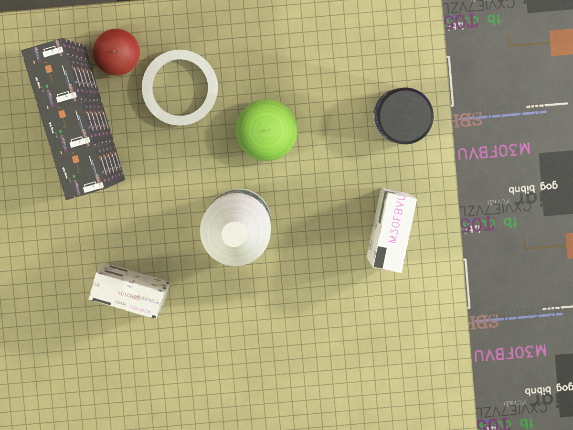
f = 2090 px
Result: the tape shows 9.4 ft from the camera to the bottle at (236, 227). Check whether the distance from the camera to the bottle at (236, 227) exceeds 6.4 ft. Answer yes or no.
yes
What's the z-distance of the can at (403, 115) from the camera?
10.1 ft
